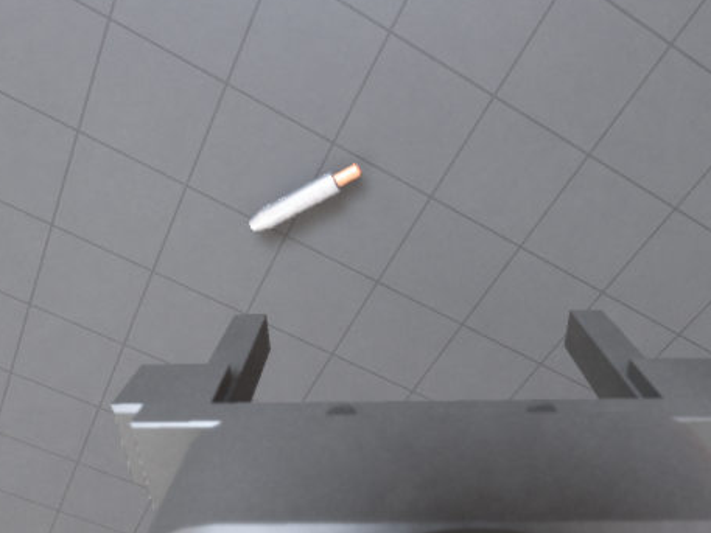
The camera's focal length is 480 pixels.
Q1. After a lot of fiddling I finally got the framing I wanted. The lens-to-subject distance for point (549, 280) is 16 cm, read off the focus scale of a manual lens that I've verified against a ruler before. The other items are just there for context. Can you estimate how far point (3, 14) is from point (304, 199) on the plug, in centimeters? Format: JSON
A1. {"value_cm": 9.4}

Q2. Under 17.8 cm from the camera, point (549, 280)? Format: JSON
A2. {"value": true}

